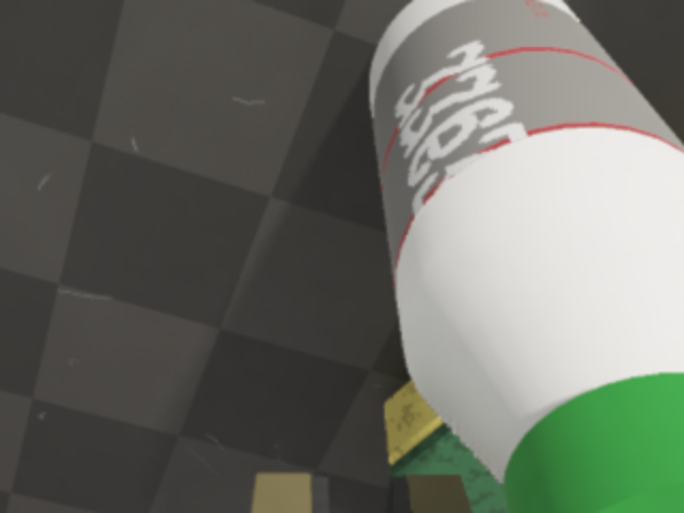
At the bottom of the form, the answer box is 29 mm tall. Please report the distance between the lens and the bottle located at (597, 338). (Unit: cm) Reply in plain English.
I'd estimate 8.5cm.
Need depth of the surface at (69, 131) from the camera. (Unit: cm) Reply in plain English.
That's 18.2cm.
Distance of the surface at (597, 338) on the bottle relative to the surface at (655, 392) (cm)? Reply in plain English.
Straight line: 0.9cm.
